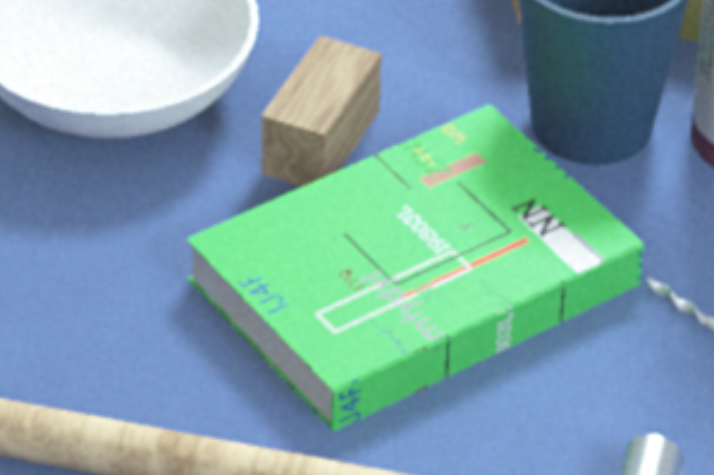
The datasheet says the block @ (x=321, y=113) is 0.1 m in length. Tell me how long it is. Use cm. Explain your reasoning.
Real size ≈ 10.0 cm (your figure)
No estimate is needed, so the answer is 10.0 cm.
